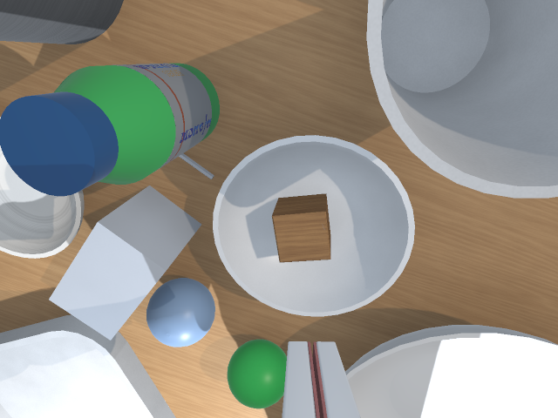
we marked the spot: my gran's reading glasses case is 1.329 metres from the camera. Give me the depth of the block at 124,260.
approx. 0.182 metres
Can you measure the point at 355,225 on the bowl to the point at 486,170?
approx. 0.122 metres
